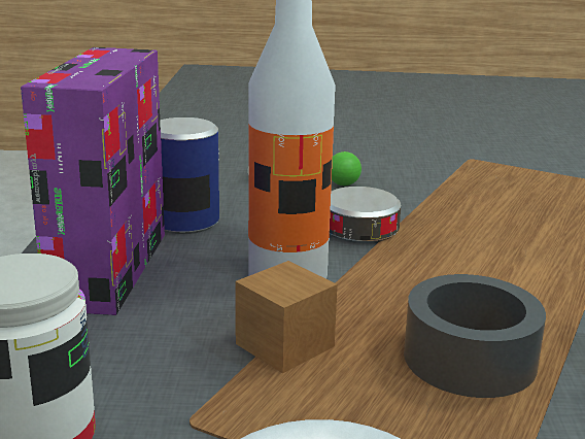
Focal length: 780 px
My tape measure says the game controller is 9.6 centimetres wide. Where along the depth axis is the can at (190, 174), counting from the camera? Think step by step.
True size ≈ 5.9 cm
Edge pixels: (163, 176), (218, 174)
Size in pixels = √((218 - 163)² + (176 - 174)²) = 55 px
Distance from the camera = focal length · true size / size in pixels = 780 · 5.9 / 55 = 83.7 cm
